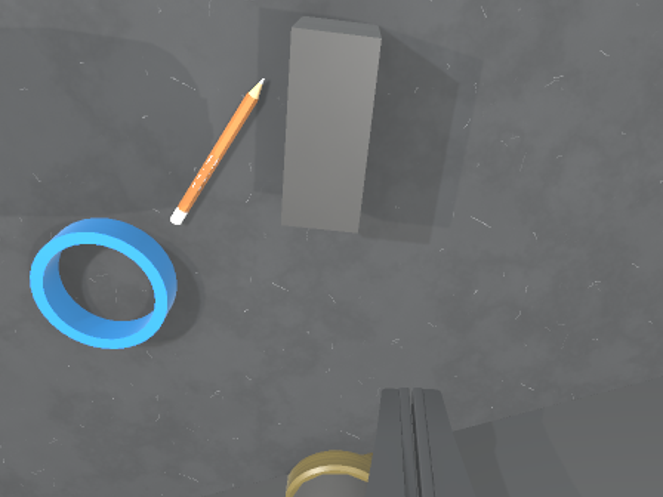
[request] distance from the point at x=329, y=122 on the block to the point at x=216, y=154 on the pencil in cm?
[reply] around 10.2 cm
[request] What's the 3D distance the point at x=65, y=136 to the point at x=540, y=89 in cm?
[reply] around 30.3 cm
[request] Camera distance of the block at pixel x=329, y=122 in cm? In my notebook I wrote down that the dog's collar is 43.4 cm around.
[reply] around 31.5 cm
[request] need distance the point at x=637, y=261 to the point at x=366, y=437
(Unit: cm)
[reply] around 25.6 cm
